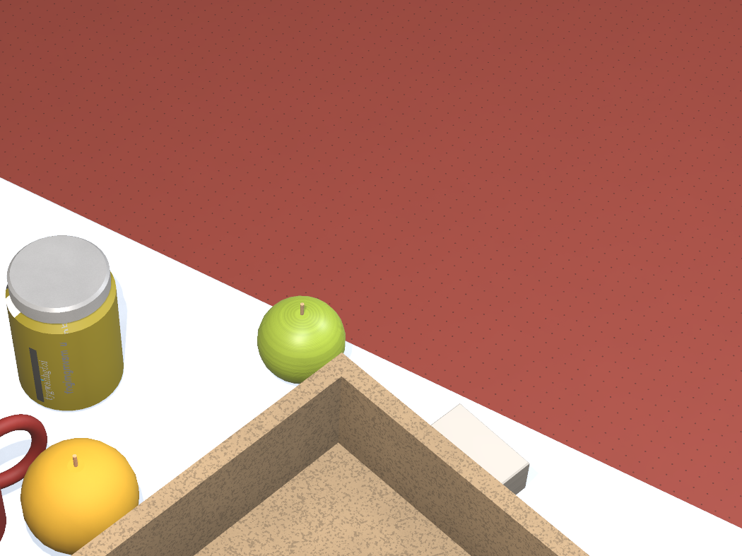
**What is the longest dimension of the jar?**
about 0.12m

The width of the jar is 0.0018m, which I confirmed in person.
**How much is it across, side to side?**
I think there's been a mix-up: it looks like 0.069m, not 0.0018m.

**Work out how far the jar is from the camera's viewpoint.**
about 1.154m

